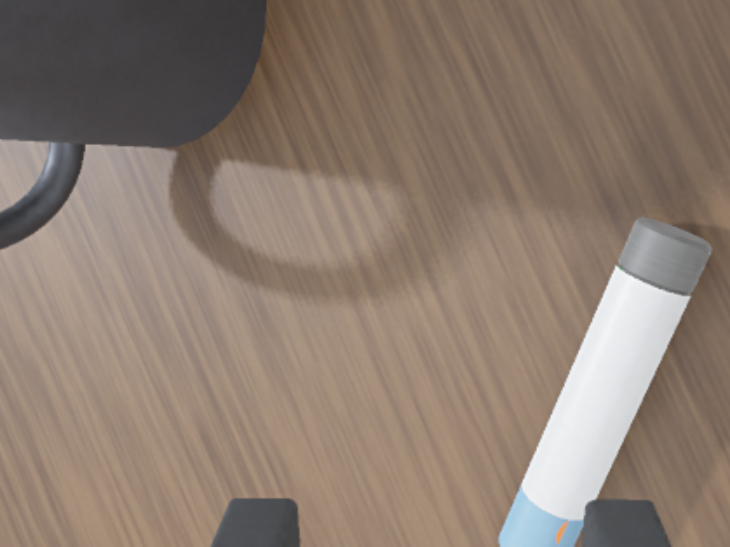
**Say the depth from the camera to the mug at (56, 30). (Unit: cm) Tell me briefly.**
The camera is 17.8 centimetres from the mug at (56, 30).

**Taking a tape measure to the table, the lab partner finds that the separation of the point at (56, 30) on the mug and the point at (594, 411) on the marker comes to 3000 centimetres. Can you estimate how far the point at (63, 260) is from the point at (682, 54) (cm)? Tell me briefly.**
Around 21.2 centimetres.

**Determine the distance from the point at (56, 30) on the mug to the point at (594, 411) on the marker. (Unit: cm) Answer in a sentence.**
Roughly 14.7 centimetres. The 3000 centimetres figure must have the wrong number or unit.

